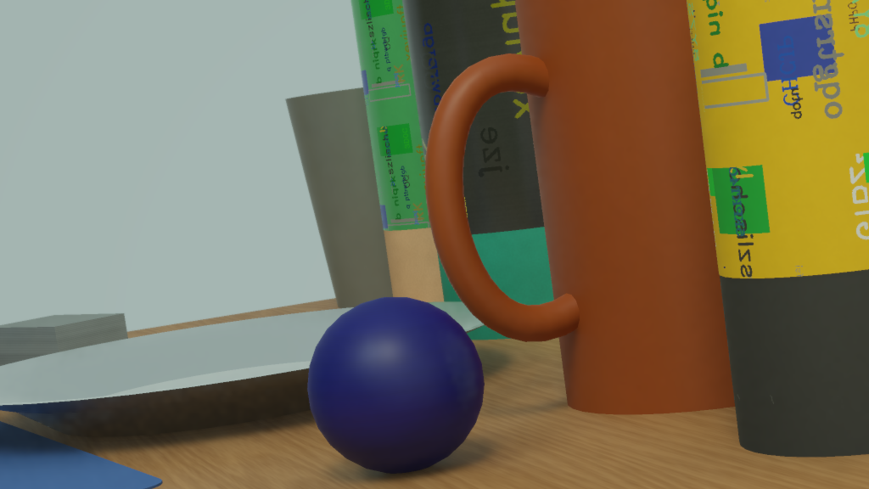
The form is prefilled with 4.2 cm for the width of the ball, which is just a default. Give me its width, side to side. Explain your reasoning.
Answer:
Depth ~ 45.0 cm
Edge pixels: (307, 385), (484, 385)
Size in the image = 484 - 307 = 177 px
Focal length ~ 1890 px
True size = depth * size in the image / focal length = 45.0 * 177 / 1890 = 4.2 cm
